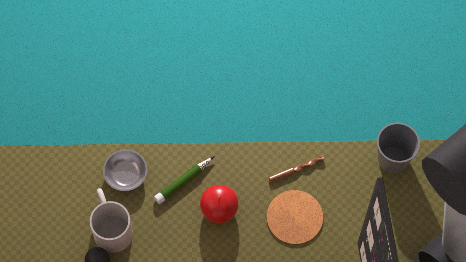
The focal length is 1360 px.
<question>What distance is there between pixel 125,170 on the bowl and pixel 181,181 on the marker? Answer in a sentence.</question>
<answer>From pixel 125,170 on the bowl to pixel 181,181 on the marker it is 0.1 m.</answer>
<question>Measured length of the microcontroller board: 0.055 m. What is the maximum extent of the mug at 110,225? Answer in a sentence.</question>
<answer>Along its longest axis, the mug at 110,225 measures 0.1 m.</answer>
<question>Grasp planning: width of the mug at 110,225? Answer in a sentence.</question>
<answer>The width across the mug at 110,225 works out to 0.07 m.</answer>
